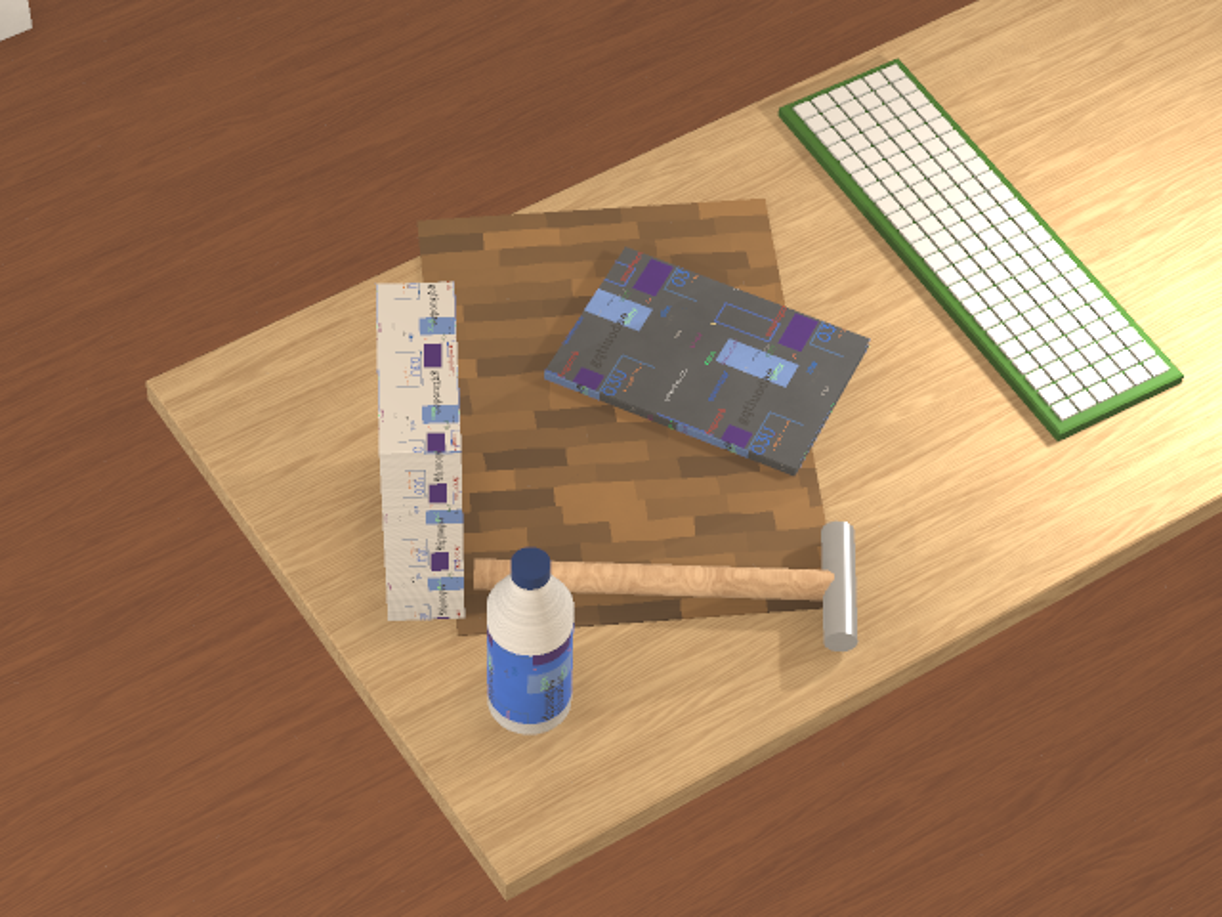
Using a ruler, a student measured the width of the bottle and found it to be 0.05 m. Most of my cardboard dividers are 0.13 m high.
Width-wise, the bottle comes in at 0.05 m.
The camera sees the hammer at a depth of 2.03 m.
